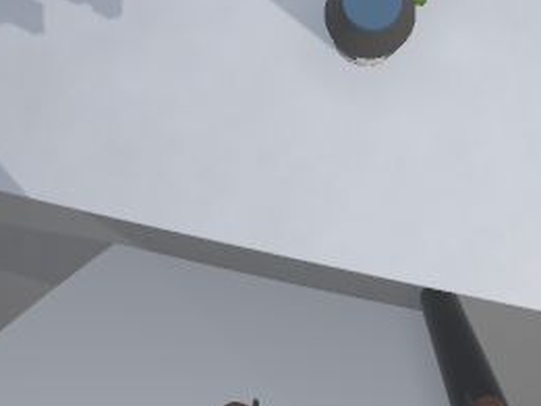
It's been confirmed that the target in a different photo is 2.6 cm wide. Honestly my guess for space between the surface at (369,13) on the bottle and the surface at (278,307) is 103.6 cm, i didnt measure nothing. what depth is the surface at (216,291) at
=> 106.1 cm.
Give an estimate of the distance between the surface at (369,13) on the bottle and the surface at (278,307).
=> 85.5 cm.
